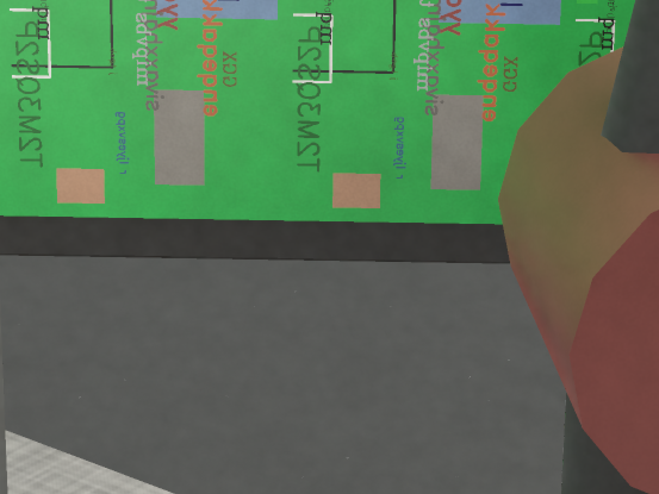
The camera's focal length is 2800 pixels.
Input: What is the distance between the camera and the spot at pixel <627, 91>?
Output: ~0.592 m
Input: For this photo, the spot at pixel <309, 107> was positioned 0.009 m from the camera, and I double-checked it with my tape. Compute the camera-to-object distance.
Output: About 0.727 m, going by the photo. Is 0.009 m a typo?
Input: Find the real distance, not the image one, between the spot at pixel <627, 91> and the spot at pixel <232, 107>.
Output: ~0.161 m
